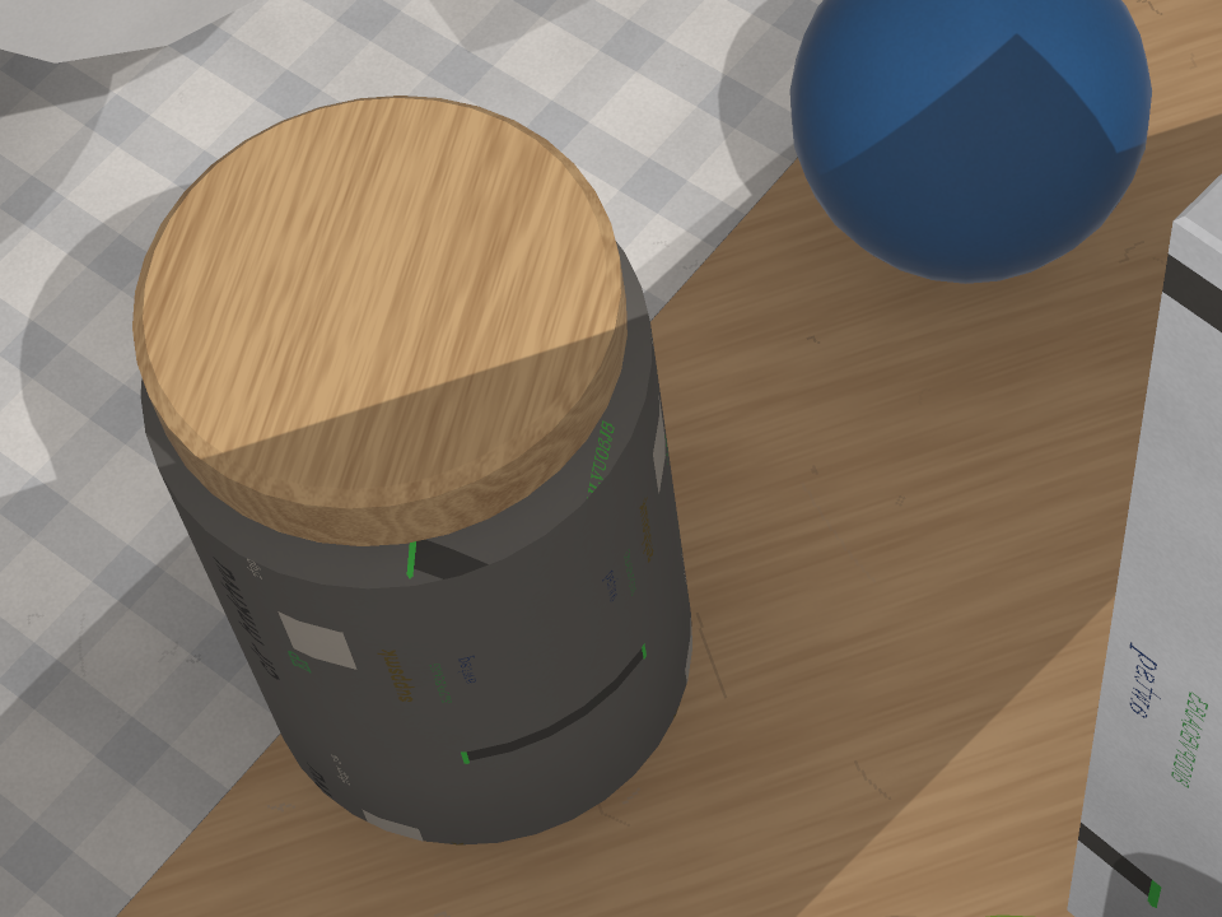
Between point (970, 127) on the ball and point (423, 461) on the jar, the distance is 0.146 metres.
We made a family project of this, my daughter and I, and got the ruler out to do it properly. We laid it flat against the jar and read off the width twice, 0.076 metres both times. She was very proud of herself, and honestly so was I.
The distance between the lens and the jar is 0.378 metres.
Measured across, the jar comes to 0.076 metres.
